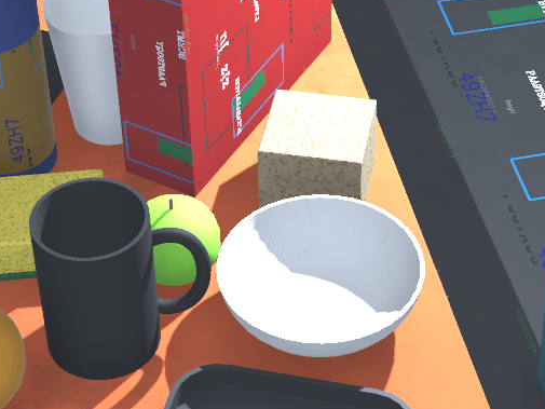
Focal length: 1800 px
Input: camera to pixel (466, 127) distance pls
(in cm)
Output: 267.1
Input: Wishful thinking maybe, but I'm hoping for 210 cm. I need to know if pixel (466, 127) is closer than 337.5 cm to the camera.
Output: Yes
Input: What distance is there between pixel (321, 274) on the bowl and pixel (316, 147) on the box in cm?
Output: 9
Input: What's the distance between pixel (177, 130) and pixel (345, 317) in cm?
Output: 18.4
